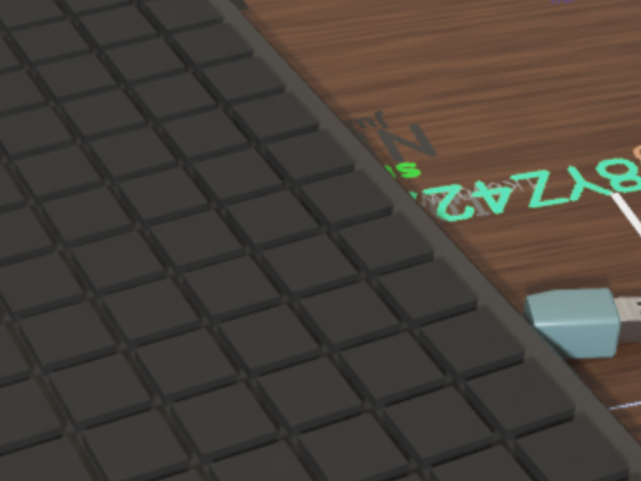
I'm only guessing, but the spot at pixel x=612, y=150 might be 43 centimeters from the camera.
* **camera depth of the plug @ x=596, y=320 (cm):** 39
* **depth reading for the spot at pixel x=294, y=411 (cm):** 35
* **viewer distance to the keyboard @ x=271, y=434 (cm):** 35
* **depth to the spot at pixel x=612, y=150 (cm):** 46
